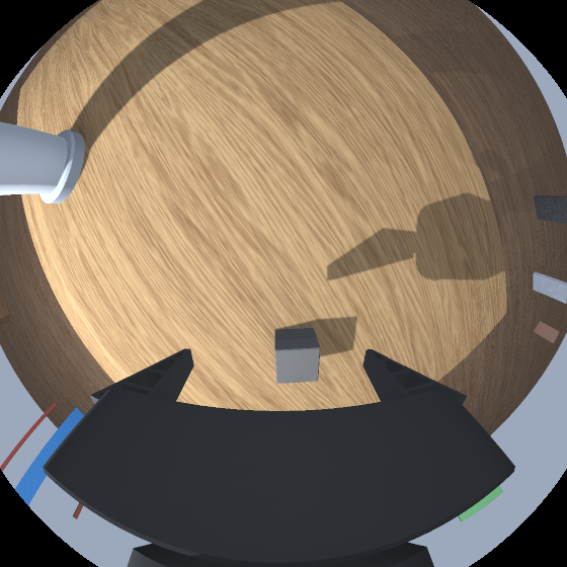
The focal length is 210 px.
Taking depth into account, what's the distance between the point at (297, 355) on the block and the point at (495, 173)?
158 centimetres
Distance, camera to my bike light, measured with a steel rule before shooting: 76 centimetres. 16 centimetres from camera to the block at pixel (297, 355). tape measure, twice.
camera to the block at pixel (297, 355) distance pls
16 centimetres
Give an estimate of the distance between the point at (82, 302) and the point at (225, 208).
22 centimetres
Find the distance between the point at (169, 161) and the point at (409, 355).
33 centimetres
